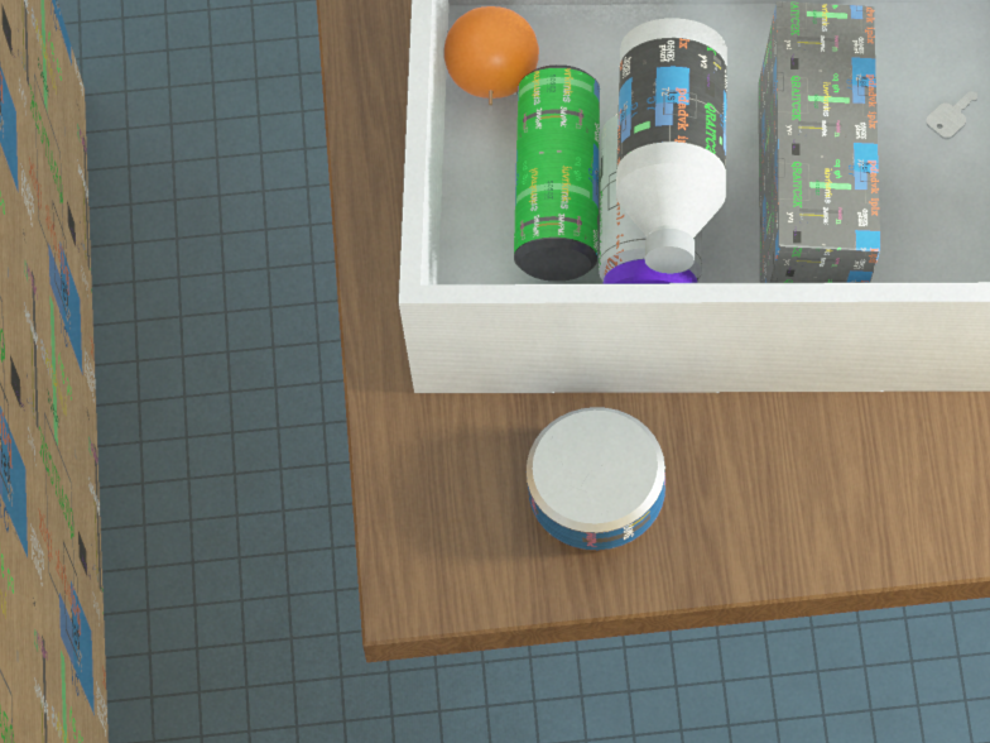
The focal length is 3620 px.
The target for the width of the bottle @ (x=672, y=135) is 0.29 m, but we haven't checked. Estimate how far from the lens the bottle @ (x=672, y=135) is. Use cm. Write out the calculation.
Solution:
True size ≈ 6.6 cm
Edge pixels: (618, 144), (725, 145)
Size in pixels = √((725 − 618)² + (145 − 144)²) = 107 px
Distance from the camera = focal length × true size / size in pixels = 3620 × 6.6 / 107 = 223.3 cm
